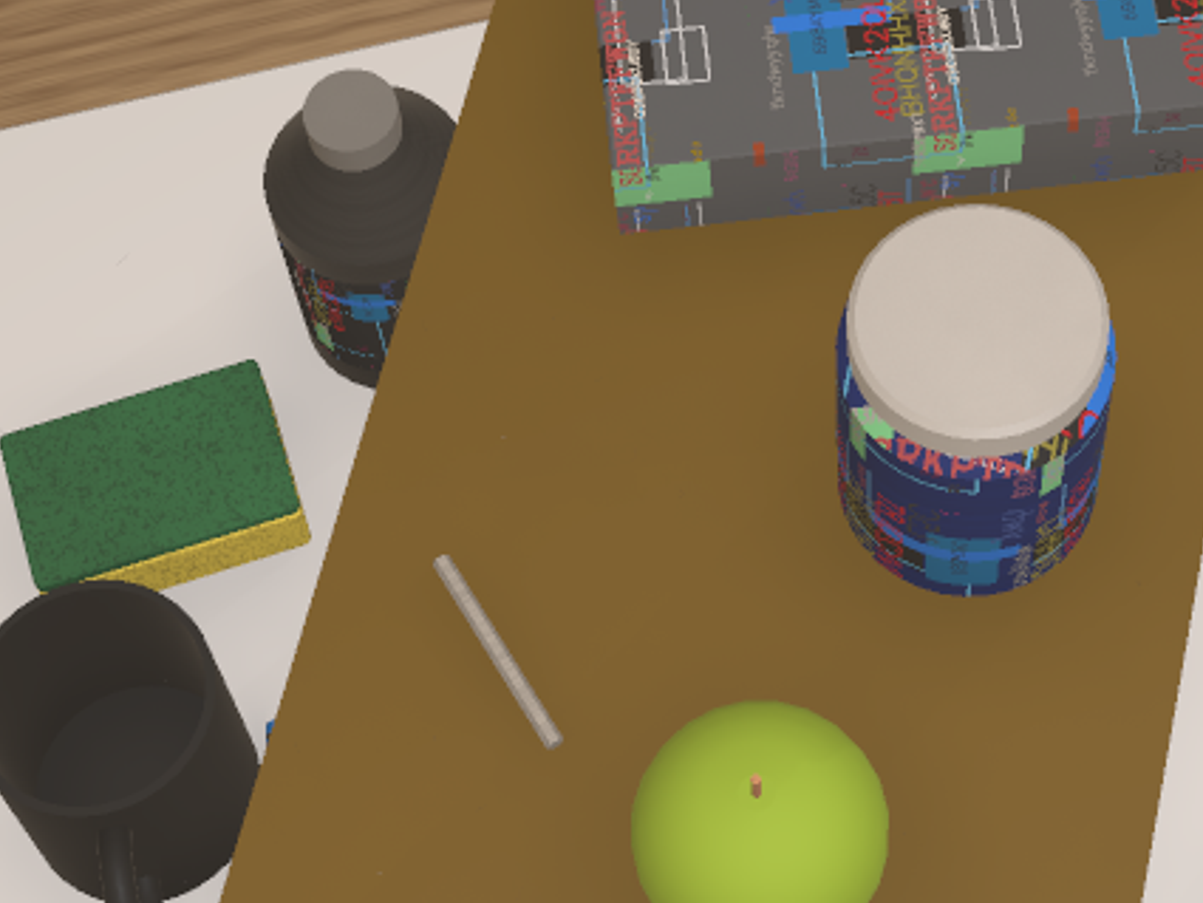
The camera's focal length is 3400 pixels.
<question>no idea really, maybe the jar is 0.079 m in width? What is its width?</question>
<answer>0.068 m</answer>
